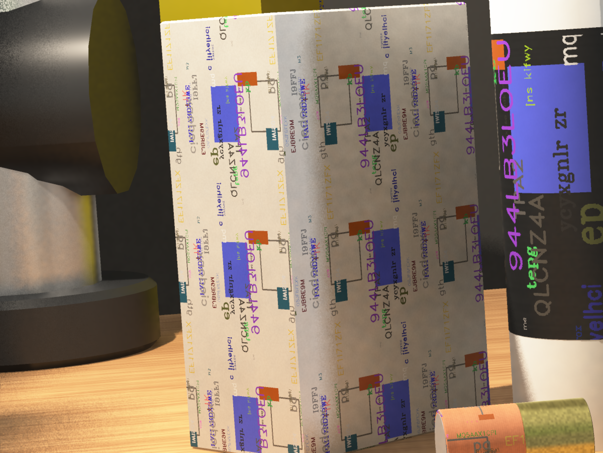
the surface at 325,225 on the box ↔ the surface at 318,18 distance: 2.9 inches.
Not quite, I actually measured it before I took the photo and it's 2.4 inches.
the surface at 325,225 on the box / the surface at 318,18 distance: 2.4 inches.
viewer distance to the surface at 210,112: 25.9 inches.
